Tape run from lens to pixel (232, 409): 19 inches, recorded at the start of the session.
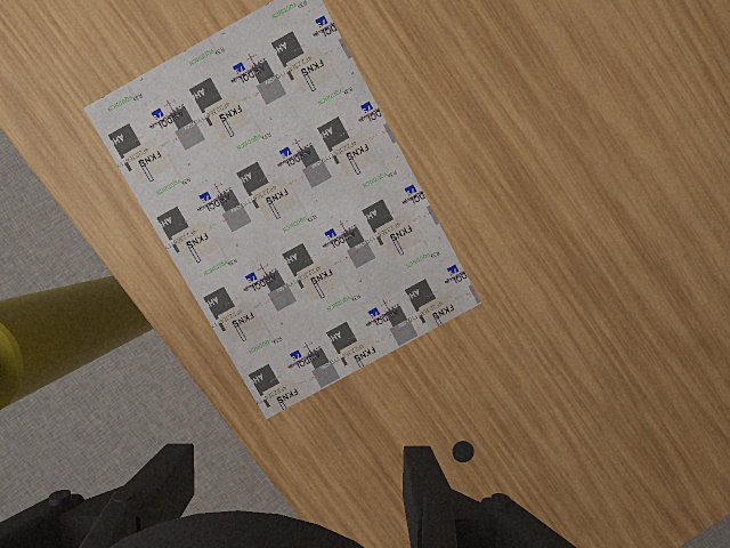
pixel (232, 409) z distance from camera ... 19 inches.
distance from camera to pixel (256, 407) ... 19 inches.
